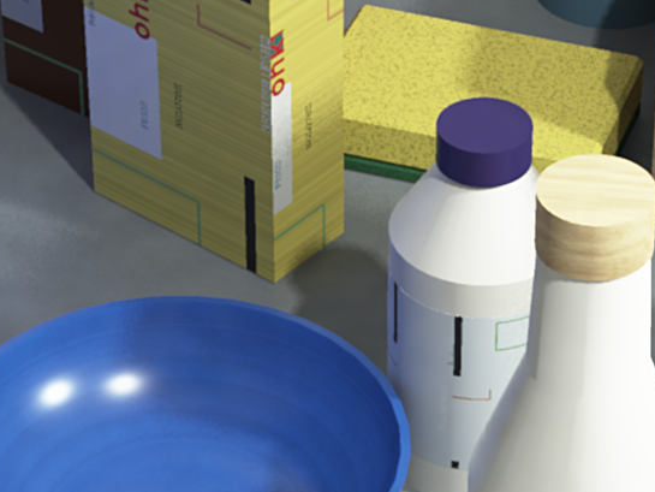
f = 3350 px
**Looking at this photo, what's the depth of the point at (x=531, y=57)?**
approximately 124.1 cm

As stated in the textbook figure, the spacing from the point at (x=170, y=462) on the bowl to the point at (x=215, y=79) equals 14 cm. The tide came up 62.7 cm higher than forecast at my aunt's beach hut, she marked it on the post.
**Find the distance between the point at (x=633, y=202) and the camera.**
approximately 84.5 cm

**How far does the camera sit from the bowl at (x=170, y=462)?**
approximately 112.2 cm

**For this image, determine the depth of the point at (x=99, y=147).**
approximately 123.4 cm

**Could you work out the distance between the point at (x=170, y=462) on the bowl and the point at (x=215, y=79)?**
14 cm

